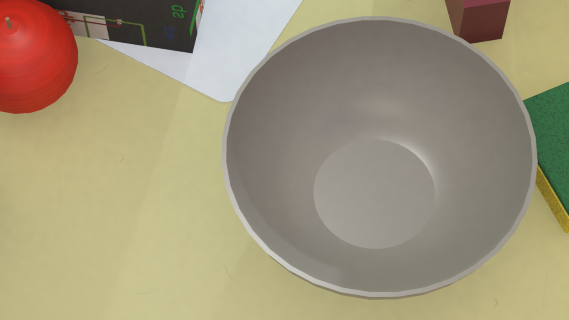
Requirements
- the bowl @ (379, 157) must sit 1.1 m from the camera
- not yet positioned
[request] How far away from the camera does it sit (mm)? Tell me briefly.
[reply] The camera is separated from the bowl @ (379, 157) by 968 mm.
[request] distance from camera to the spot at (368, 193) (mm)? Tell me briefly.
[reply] The scene depth at the spot at (368, 193) is 957 mm.
